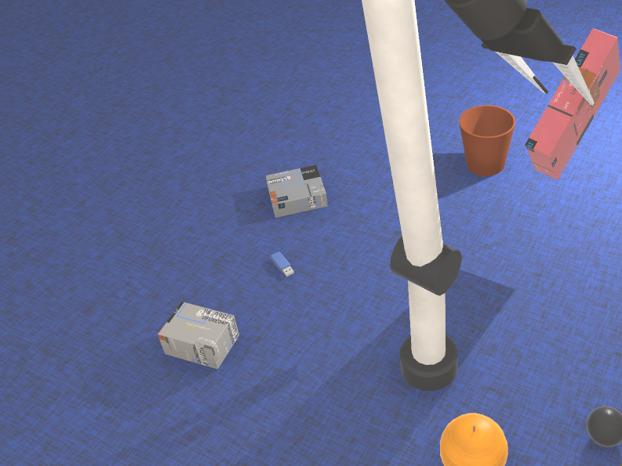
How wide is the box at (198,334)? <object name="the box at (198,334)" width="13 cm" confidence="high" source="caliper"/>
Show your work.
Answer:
Physical size = 13.0 cm, as given
No estimate is needed, so the answer is 13.0 cm.
